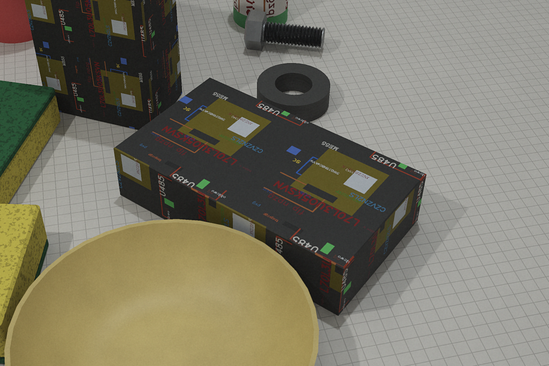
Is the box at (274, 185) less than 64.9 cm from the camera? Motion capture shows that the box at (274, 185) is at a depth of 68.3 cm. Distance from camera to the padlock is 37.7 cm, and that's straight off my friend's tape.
No.
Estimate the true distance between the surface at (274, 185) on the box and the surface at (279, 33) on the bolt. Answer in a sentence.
A straight line from the surface at (274, 185) on the box to the surface at (279, 33) on the bolt would be 29.7 cm long.
